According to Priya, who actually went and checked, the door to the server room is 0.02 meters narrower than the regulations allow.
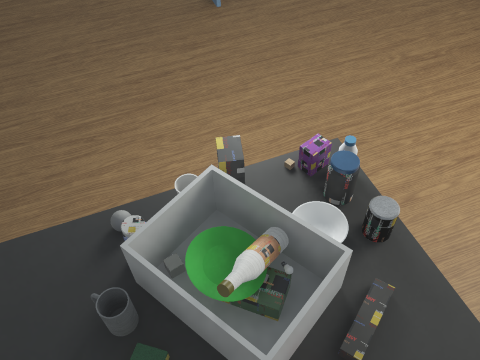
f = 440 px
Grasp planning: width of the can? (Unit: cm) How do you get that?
Depth ≈ 108.4 cm
Opposite edges: (366, 213), (394, 224)
Size in pixels = √((394 − 366)² + (224 − 213)²) = 30 px
Physical size = depth × size in pixels ÷ focal length = 108.4 × 30 ÷ 440 = 7.4 cm
